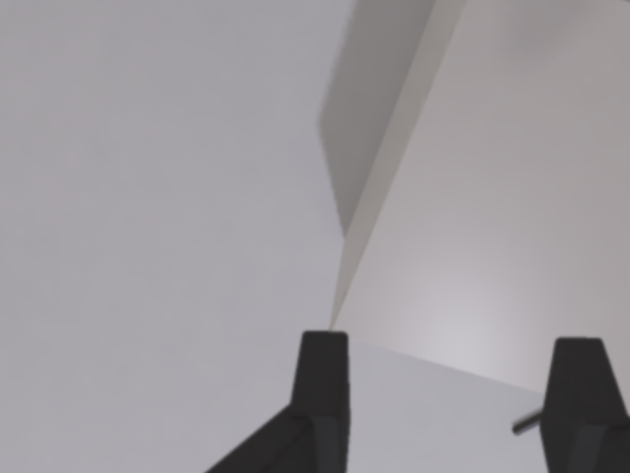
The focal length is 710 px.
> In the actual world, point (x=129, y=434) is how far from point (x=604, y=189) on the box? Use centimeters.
approx. 25.4 cm
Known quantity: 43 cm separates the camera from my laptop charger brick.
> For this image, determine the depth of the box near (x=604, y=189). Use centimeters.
approx. 17.6 cm
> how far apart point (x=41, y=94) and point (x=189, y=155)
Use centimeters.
approx. 5.1 cm
